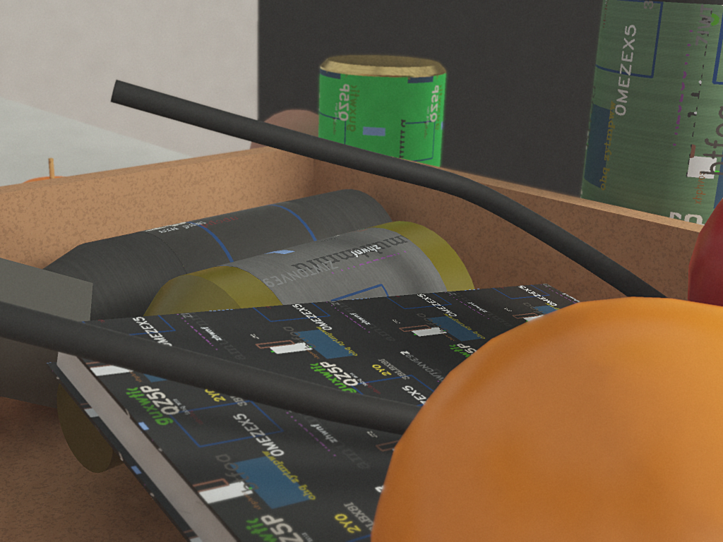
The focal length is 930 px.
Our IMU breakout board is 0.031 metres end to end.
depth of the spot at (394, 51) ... 2.75 metres.
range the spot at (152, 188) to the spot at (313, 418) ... 0.22 metres.
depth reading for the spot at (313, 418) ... 0.21 metres.
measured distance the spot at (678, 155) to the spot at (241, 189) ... 0.2 metres.
